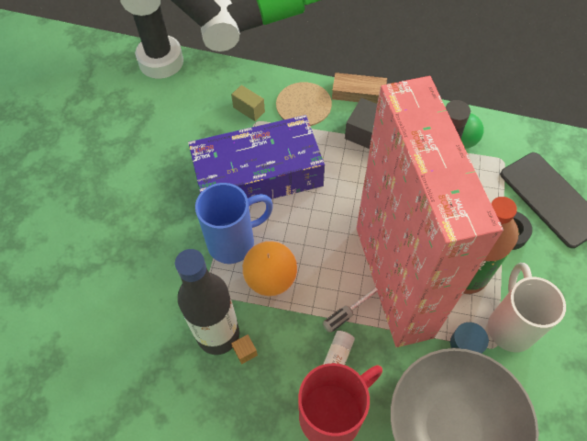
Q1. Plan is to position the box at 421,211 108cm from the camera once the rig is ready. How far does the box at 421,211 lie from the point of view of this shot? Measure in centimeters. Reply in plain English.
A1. The camera is 56cm from the box at 421,211.

